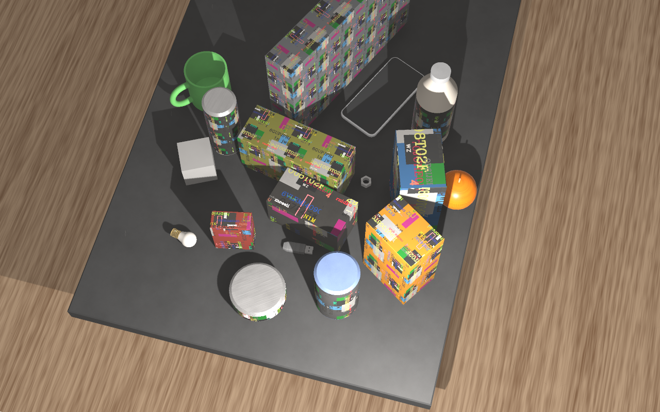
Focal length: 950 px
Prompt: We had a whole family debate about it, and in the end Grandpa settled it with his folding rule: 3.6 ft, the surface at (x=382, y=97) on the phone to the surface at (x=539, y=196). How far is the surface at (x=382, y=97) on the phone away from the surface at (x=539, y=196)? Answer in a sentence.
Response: It's 3.6 ft, as stated.

